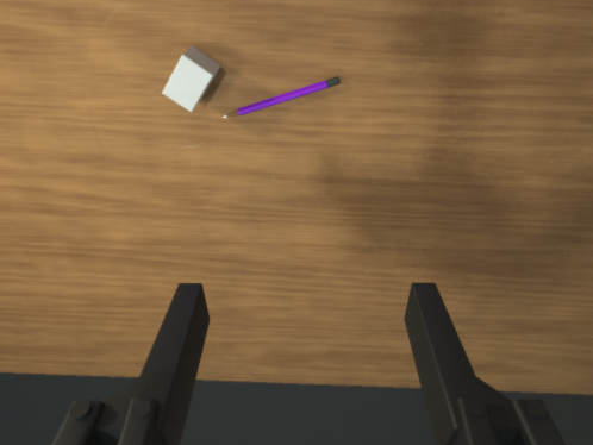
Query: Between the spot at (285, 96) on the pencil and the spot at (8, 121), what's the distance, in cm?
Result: 27.8
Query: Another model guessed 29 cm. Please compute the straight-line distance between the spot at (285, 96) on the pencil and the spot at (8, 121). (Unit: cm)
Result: 27.8
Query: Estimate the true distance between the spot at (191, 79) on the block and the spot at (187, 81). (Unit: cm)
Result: 0.4
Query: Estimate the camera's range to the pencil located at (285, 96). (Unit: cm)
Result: 37.4
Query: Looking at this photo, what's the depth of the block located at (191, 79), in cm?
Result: 34.1
